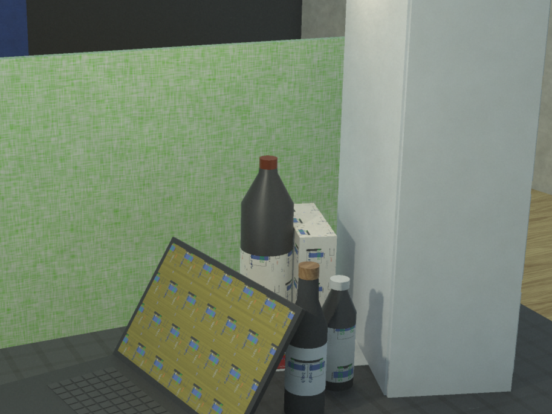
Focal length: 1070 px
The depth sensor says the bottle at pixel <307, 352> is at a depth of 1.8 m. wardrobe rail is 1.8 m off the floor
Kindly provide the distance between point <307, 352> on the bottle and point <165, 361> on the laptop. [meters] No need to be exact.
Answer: 0.3 m
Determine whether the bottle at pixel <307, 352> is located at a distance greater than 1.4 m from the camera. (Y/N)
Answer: Y
